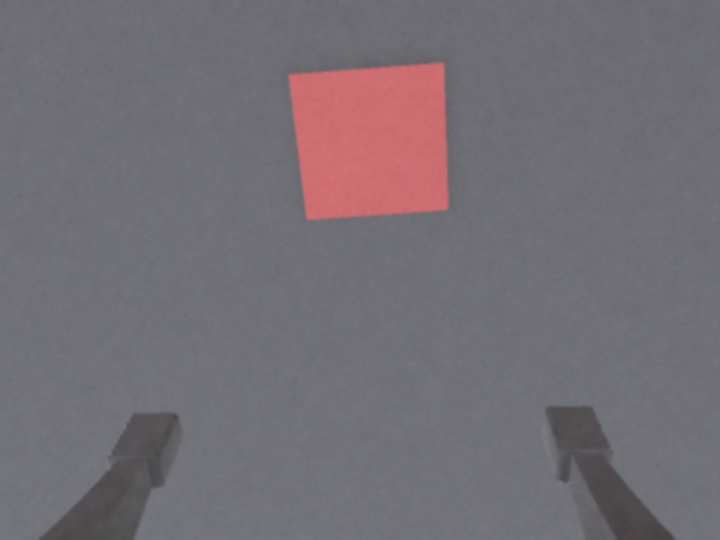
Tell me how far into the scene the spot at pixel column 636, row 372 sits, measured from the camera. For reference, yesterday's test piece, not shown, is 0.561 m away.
Roughly 0.393 m.
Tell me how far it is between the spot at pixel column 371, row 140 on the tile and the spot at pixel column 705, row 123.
Around 0.167 m.
